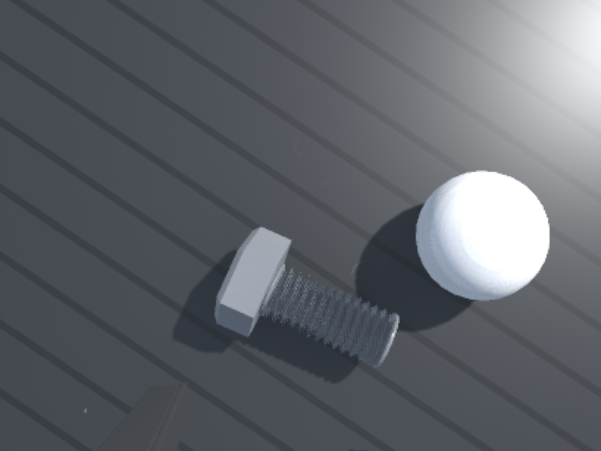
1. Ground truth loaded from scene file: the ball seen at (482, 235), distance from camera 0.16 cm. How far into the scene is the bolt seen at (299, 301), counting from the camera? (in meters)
0.18 meters
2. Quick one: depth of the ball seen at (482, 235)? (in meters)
About 0.16 meters, going by the photo. Is 0.16 cm a typo?
